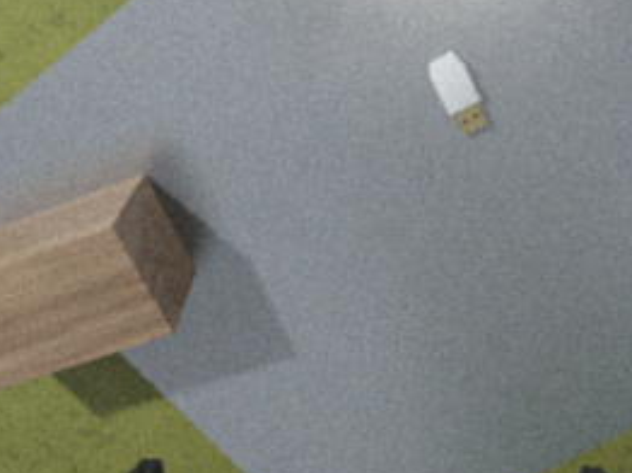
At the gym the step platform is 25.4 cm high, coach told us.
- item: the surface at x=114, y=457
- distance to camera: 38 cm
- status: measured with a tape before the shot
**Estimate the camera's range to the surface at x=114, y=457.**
38 cm

